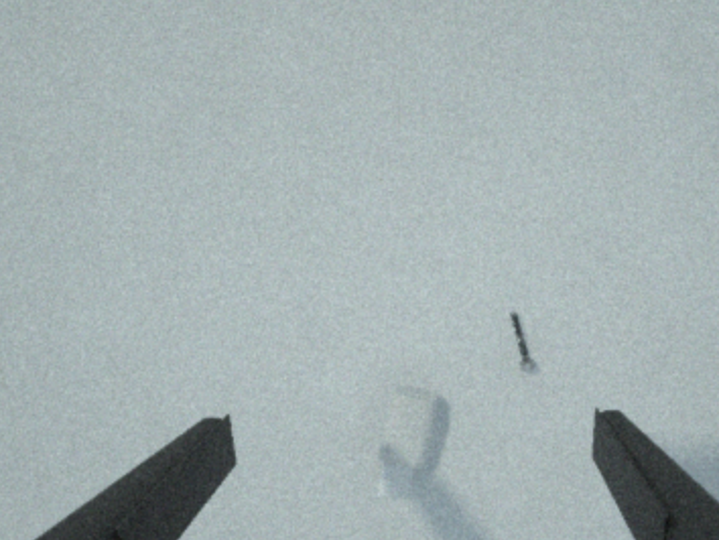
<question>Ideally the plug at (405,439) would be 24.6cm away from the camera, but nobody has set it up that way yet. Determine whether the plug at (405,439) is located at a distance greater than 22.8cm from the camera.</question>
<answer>no</answer>
